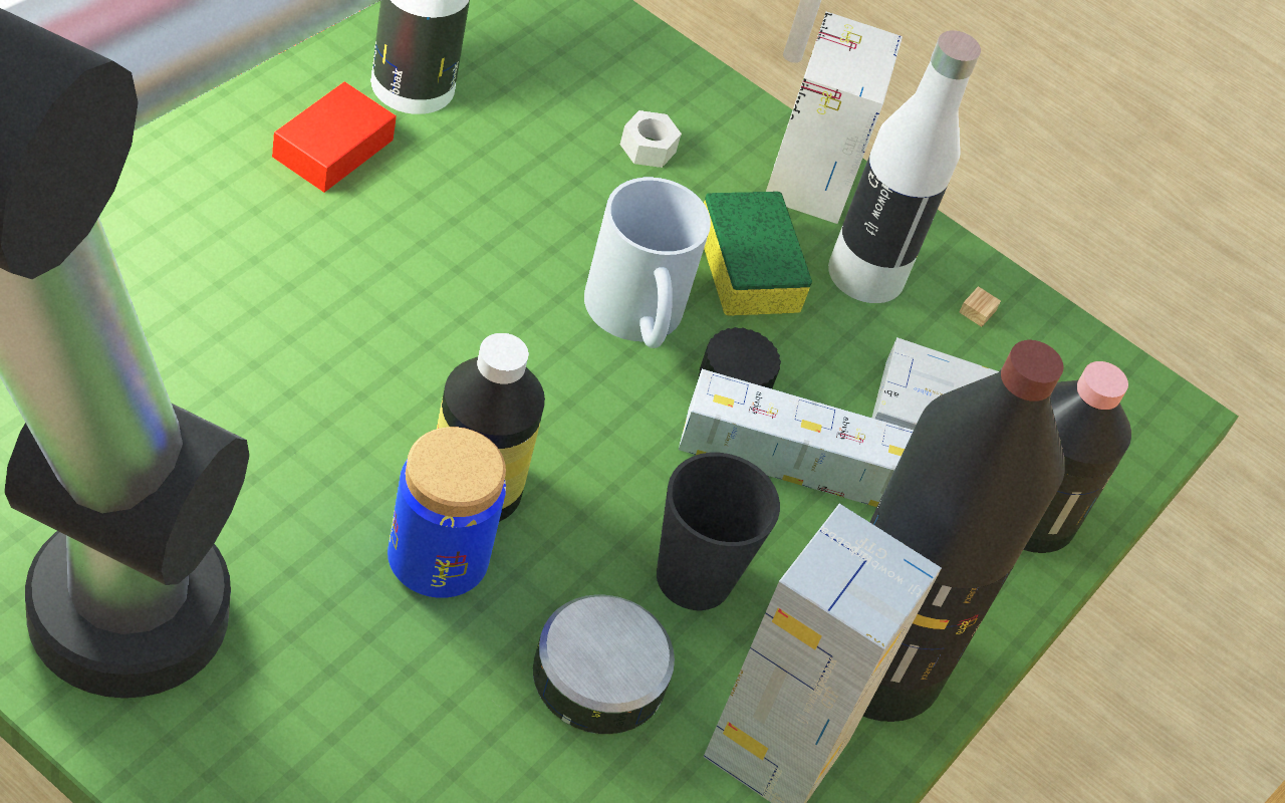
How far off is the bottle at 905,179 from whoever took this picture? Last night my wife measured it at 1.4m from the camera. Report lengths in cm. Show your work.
Depth: about 140.0 cm (your figure)
So the depth is 140.0 cm.
